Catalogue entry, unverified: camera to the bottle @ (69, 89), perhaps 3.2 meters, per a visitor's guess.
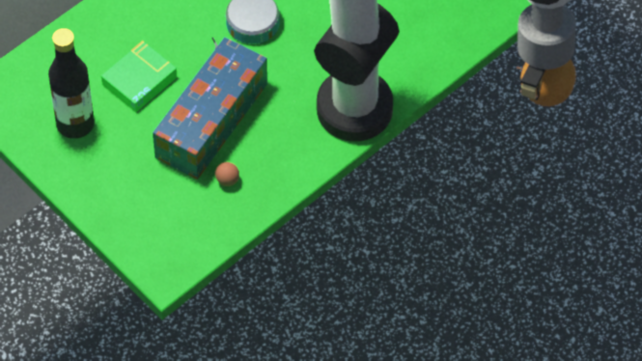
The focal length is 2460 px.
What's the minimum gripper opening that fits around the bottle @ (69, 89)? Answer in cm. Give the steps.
Distance: about 367.3 cm
Edge pixels: (50, 86), (89, 81)
Apparent span = sqrt((89 - 50)^2 + (86 - 81)^2) = 39 px
True span = distance * apparent span / focal length = 367.3 * 39 / 2460 = 5.8 cm
